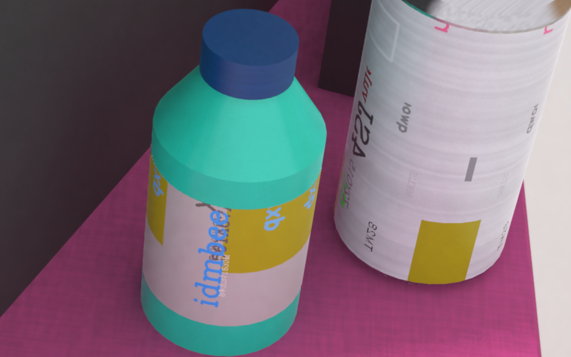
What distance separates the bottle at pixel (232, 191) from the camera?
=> 461mm
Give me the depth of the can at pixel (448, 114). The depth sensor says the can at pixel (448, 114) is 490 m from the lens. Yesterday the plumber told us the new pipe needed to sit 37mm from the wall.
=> I think there's been a mix-up: it looks like 491mm, not 490 m.
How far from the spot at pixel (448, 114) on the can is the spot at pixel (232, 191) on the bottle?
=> 81mm
